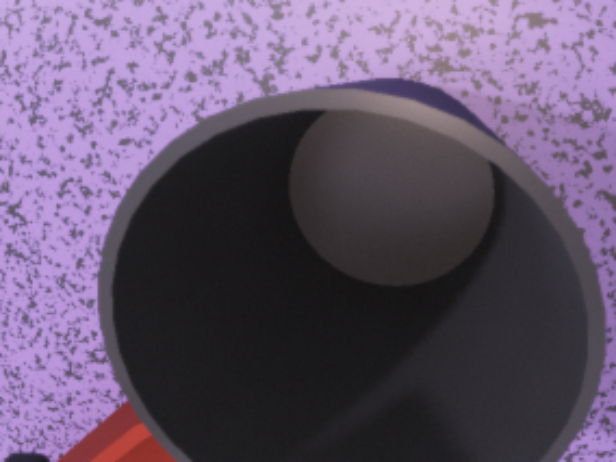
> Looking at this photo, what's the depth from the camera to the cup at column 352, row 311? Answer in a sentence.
The cup at column 352, row 311 sits 190 mm from the camera.
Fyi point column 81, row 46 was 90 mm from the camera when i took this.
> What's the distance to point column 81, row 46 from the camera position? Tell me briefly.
The depth of point column 81, row 46 is 90 mm.
